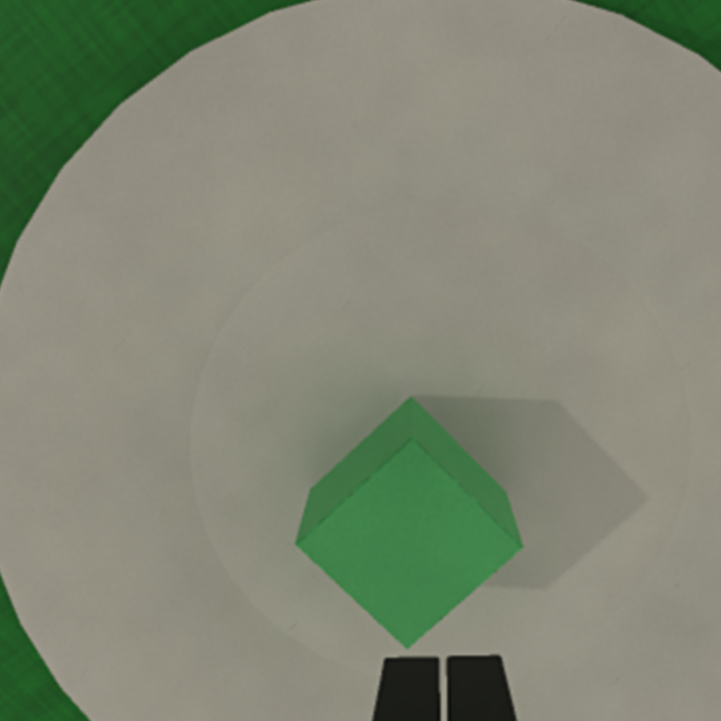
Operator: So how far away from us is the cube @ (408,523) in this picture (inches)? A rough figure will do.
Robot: The camera is separated from the cube @ (408,523) by 8 in.
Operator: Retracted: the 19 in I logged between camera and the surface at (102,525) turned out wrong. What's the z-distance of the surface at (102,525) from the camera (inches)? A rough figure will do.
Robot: The range from the camera to the surface at (102,525) is 9 in.
